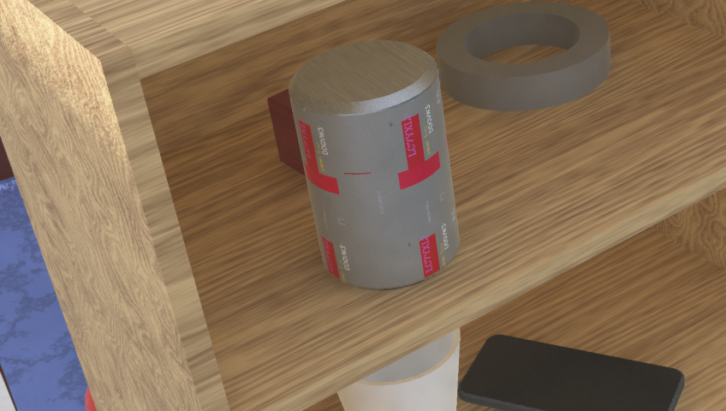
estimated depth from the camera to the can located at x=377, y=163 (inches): 22.8
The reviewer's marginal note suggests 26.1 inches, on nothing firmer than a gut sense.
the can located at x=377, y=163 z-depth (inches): 22.8
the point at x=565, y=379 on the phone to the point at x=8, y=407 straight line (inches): 70.2
